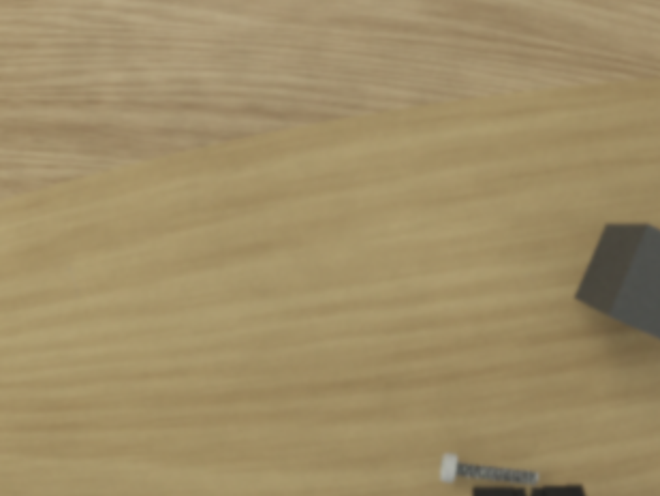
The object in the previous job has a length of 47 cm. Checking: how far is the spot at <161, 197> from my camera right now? 15.8 cm.
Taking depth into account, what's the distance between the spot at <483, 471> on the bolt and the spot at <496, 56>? It comes to 10.9 cm.
